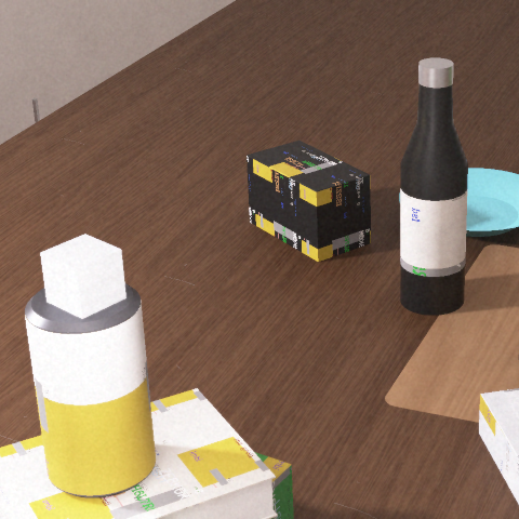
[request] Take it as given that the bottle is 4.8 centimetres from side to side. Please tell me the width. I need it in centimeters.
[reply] 4.8
